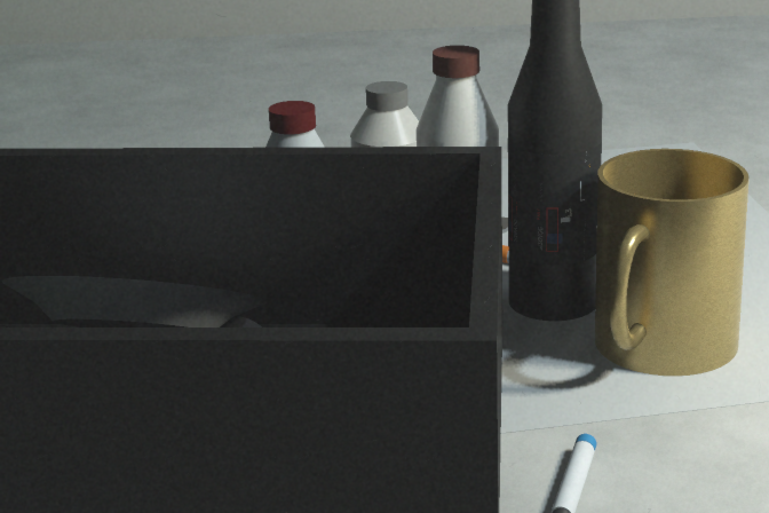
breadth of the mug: 8.7cm
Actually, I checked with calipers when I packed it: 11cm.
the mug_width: 11cm
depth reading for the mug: 104.2cm
